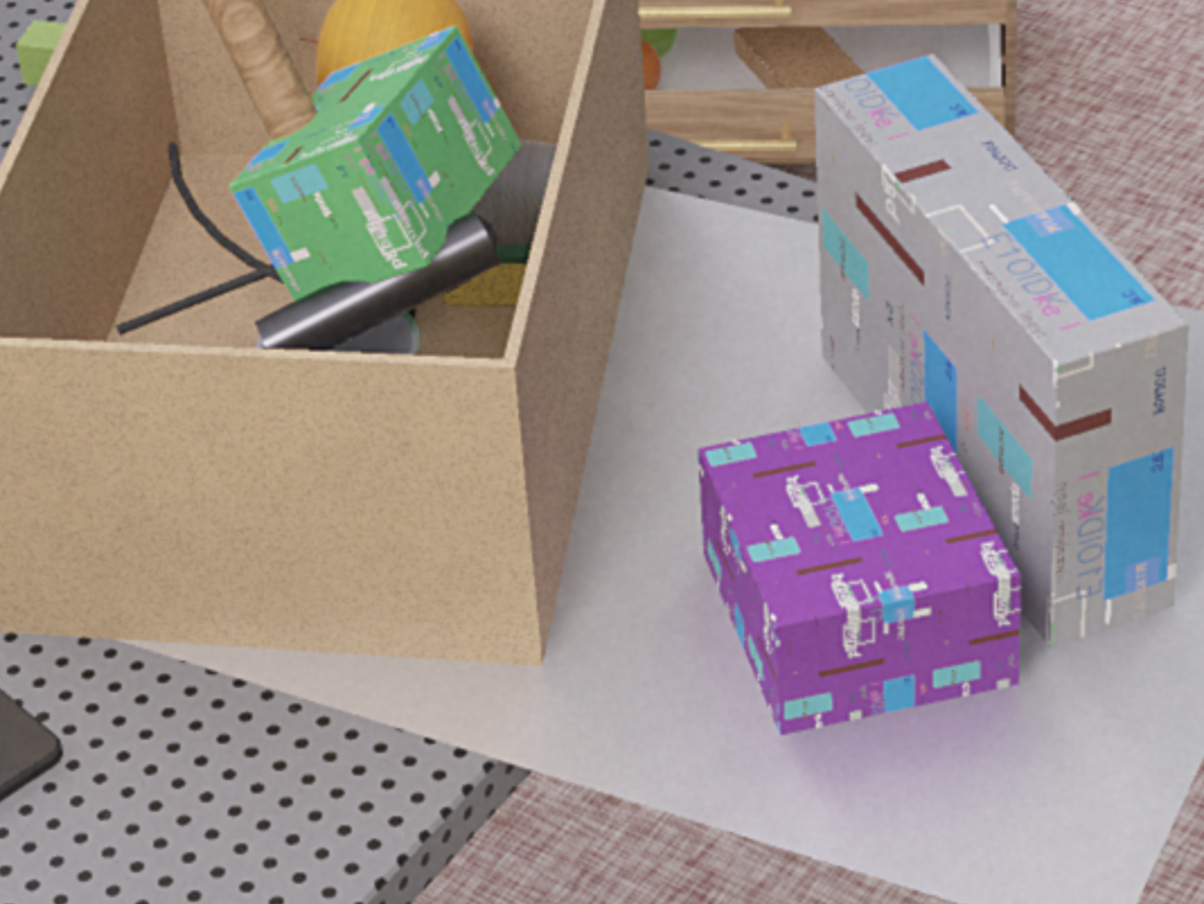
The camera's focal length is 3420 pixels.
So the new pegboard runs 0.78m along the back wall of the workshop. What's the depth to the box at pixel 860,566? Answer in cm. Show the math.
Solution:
Actual size ≈ 12.5 cm
Edge pixels: (722, 595), (997, 536)
Apparent size = √((997 − 722)² + (595 − 536)²) = 281 px
Depth = focal length × actual size ÷ apparent size = 3420 × 12.5 ÷ 281 = 152.1 cm
